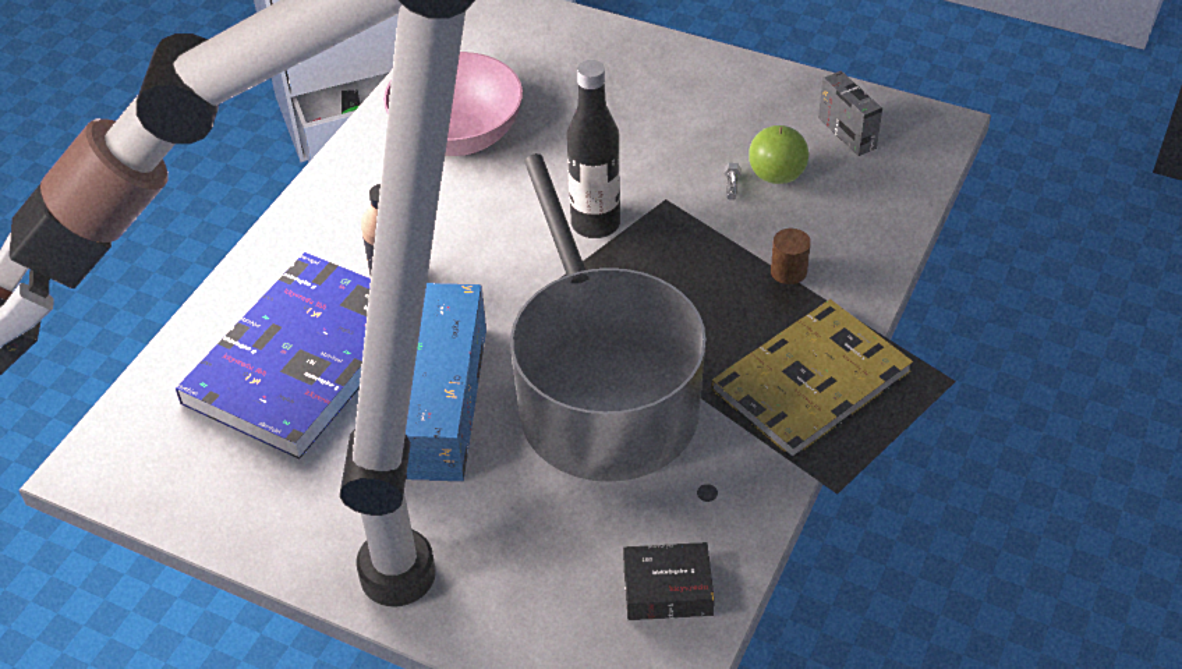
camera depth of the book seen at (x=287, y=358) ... 5.5 feet
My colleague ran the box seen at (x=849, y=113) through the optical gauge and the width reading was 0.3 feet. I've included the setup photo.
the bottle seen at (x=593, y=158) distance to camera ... 5.4 feet
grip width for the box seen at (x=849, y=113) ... 0.3 feet
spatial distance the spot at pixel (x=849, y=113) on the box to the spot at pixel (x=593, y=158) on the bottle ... 1.1 feet
